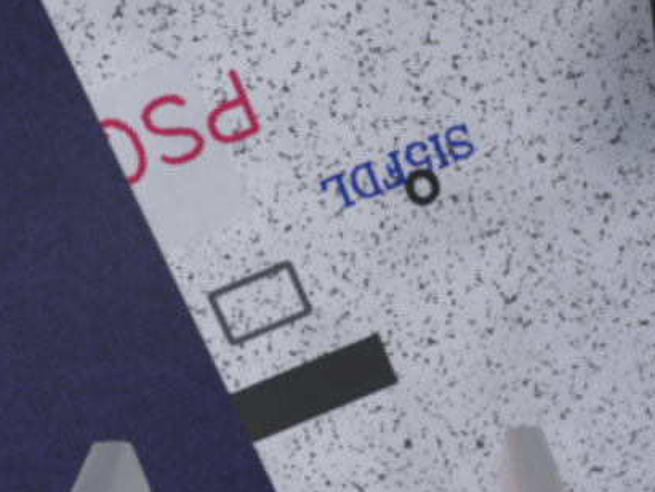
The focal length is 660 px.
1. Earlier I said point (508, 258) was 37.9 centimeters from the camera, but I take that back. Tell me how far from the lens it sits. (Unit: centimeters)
32
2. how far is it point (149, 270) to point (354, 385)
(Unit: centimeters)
66.2
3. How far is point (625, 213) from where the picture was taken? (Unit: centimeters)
31.8
